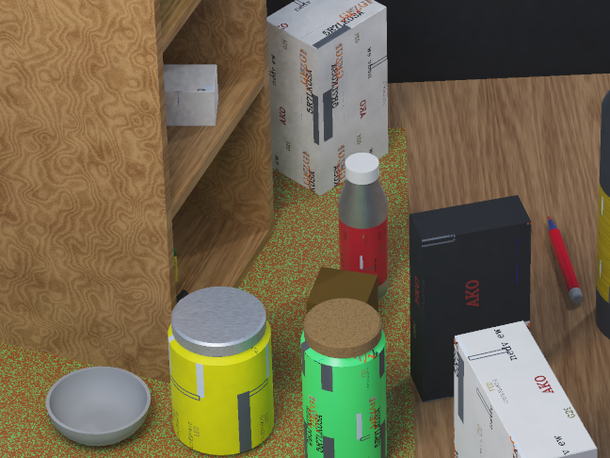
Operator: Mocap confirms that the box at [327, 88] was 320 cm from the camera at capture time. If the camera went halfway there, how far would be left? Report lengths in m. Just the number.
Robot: 1.6
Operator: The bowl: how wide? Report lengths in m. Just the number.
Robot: 0.08
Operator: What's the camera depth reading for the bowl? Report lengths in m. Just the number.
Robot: 3.06
